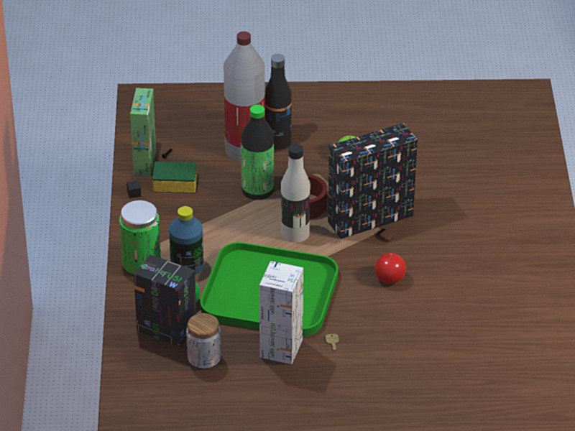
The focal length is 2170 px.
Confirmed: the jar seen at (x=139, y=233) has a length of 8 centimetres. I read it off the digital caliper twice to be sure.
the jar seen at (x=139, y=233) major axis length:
8 centimetres
